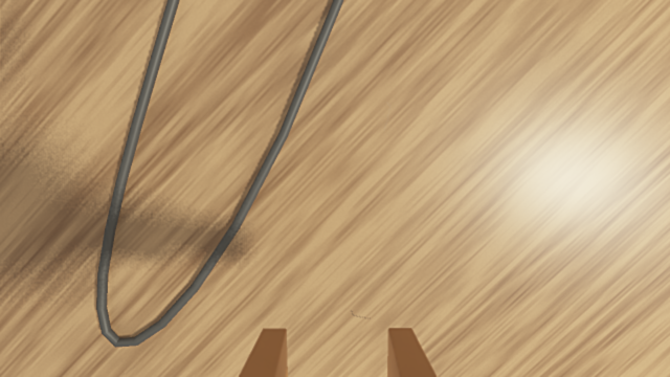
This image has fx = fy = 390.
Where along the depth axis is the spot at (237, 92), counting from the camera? 16.4 cm
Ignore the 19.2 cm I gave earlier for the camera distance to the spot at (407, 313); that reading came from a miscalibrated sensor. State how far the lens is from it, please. 18.3 cm
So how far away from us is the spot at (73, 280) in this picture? 17.4 cm
